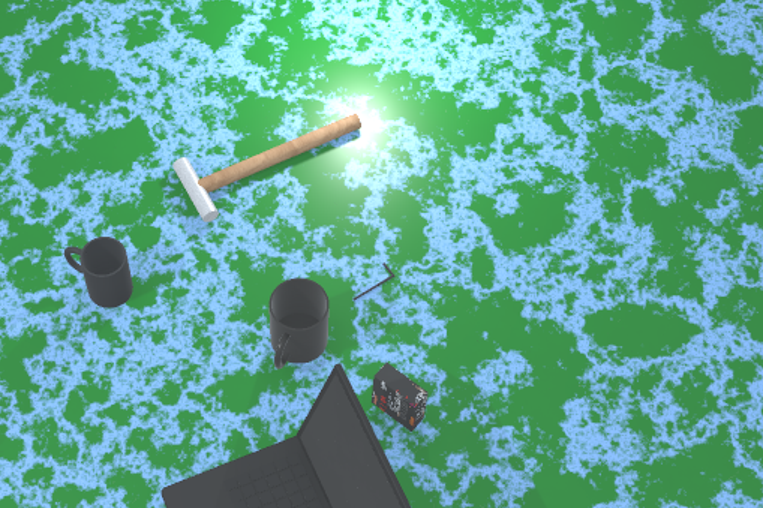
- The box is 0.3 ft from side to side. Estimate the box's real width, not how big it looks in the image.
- 0.3 ft
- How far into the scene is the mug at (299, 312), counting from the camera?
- Around 7.4 ft
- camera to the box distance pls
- Around 6.9 ft
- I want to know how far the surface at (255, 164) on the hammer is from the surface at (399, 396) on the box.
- Around 1.6 ft
